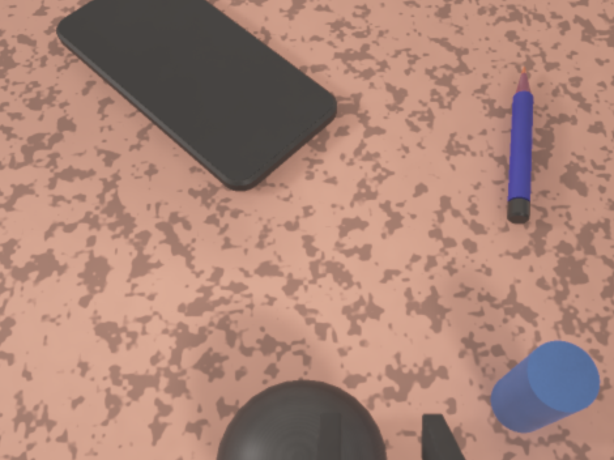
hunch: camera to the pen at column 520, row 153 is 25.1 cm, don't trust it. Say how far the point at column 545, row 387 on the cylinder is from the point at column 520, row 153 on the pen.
approx. 12.4 cm
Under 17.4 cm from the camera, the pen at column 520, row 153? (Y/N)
N
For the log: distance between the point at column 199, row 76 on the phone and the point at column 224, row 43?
approx. 2.4 cm
